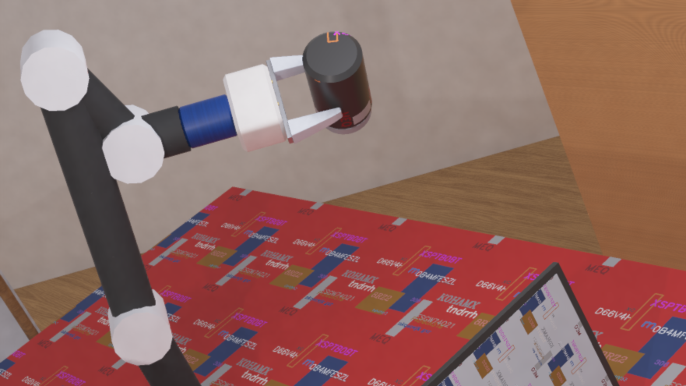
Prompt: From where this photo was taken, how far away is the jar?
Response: 157 centimeters.

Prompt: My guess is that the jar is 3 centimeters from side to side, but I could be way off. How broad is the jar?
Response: Roughly 7 centimeters.

